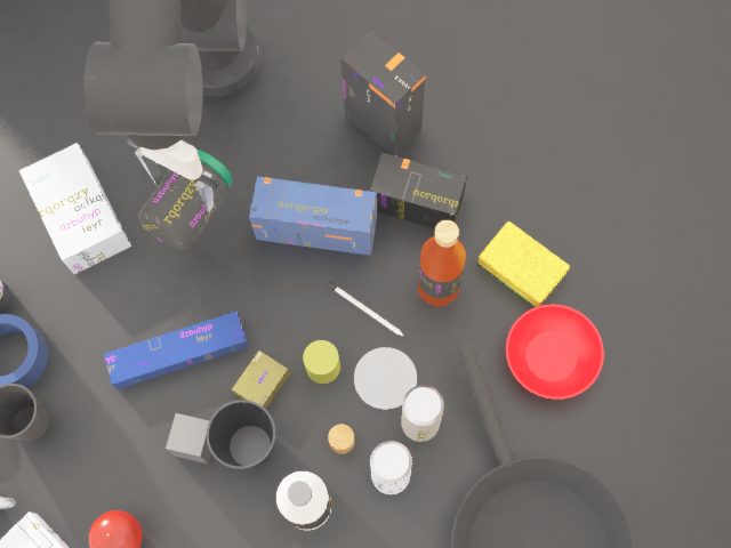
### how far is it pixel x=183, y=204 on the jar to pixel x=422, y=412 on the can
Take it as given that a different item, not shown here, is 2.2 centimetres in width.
Straight line: 41.3 centimetres.

